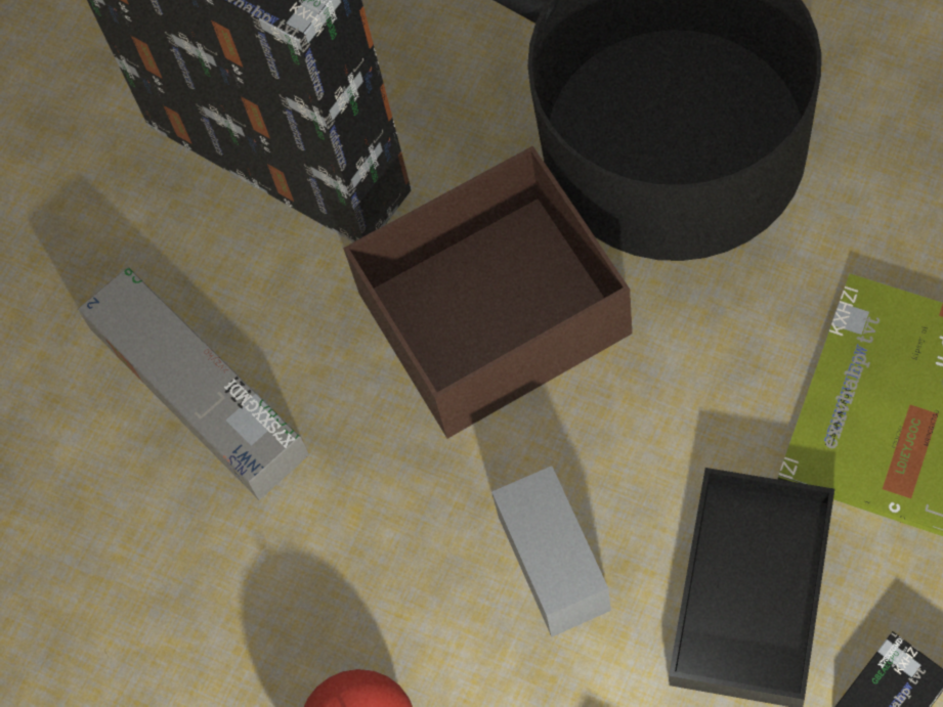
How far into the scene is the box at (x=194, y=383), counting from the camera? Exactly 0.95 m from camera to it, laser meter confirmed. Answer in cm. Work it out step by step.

Depth = 95.0 cm (from the question)
So the depth is 95.0 cm.
